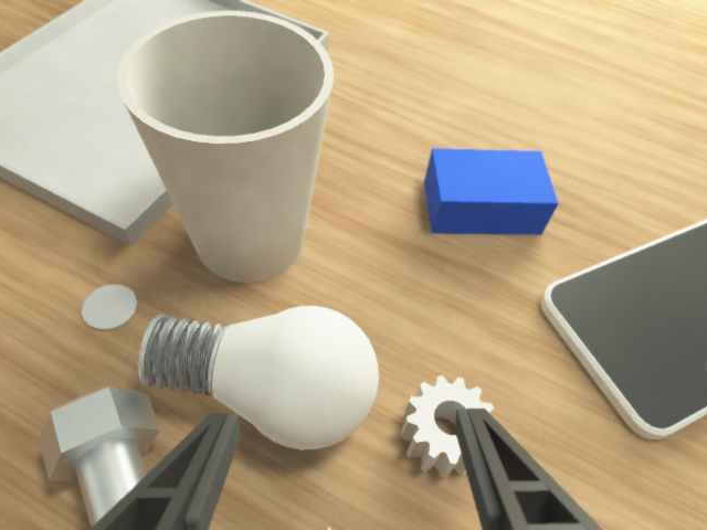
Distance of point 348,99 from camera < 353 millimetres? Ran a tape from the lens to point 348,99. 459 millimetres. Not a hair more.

no

